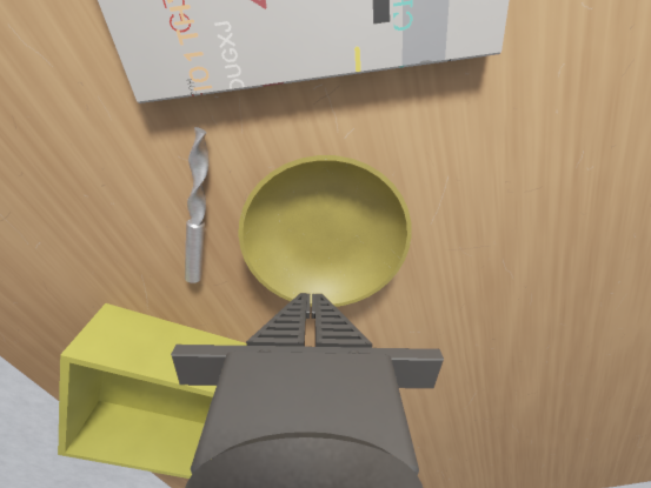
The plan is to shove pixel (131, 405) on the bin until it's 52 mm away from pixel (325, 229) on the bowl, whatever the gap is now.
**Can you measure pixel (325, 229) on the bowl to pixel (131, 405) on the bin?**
300 mm

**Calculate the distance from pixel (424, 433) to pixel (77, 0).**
488 mm

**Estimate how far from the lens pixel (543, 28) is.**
180 mm

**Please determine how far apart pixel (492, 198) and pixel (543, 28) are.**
100 mm

